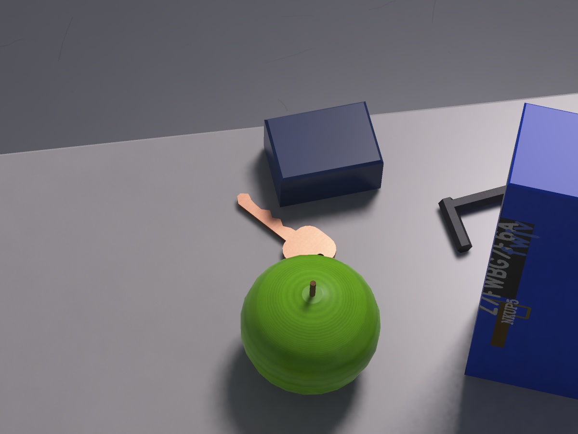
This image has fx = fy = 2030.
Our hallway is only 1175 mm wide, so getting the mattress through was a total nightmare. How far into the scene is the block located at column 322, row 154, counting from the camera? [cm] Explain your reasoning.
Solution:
Real span ≈ 5.1 cm
Endpoints: (269, 164), (378, 143)
Apparent span = √((378 - 269)² + (164 - 143)²) = 111 px
Distance from the camera = focal length · real span / apparent span = 2030 · 5.1 / 111 = 93.3 cm
